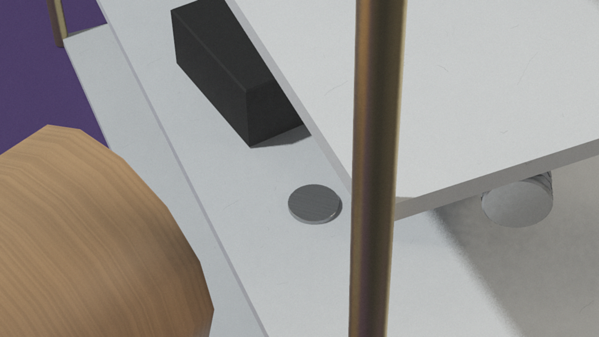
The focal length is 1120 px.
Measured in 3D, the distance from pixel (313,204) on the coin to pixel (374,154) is 20.5cm.
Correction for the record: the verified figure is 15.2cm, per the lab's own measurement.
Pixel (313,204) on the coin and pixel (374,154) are 15.2cm apart.
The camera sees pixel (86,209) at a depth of 18cm.
